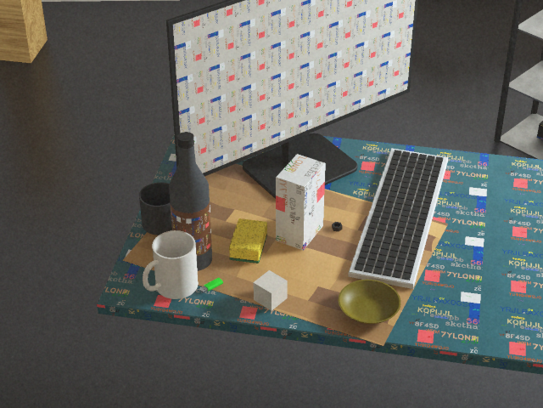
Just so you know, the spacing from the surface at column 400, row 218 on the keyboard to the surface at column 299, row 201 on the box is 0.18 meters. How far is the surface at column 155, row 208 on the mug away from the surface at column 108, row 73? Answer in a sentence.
I get 1.41 meters.
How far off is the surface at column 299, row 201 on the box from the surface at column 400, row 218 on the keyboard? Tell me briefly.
0.18 meters
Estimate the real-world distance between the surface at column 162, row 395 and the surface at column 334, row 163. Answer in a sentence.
It comes to 0.6 meters.
